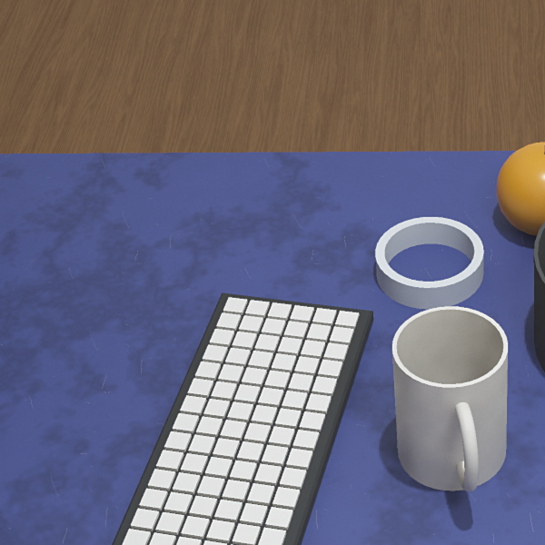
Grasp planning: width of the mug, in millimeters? It measures about 79 mm.
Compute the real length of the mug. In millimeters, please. 135 mm.
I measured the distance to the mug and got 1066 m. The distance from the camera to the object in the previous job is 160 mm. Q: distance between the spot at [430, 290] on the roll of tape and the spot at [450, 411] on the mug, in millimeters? Around 206 mm.
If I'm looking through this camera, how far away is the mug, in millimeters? Roughly 1066 mm. The 1066 m figure must have the wrong number or unit.
